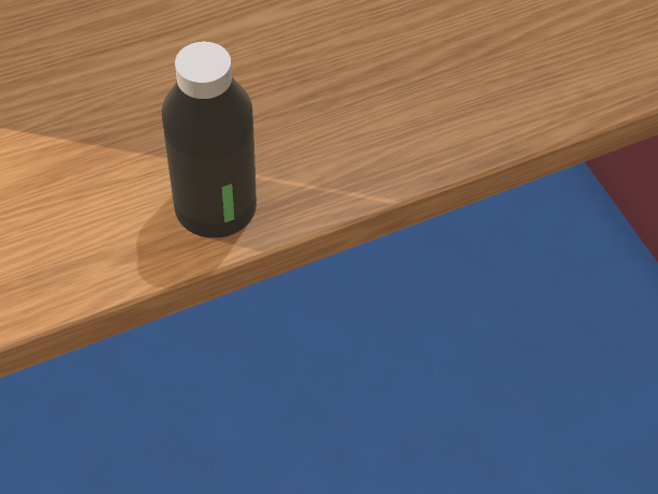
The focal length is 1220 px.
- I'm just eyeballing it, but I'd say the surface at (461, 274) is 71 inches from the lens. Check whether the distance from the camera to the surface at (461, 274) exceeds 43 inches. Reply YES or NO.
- YES
